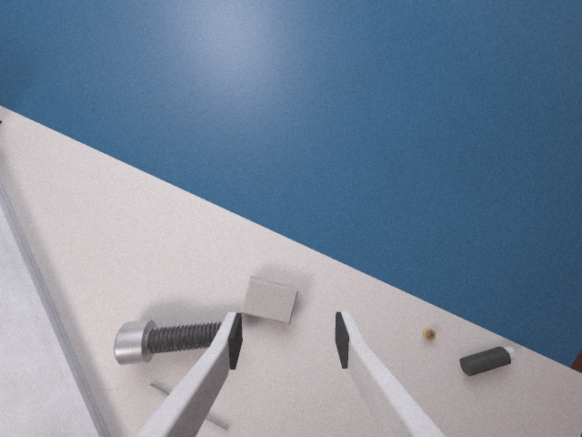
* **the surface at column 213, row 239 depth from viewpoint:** 24 centimetres
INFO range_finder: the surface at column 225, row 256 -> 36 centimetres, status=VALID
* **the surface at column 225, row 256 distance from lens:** 36 centimetres
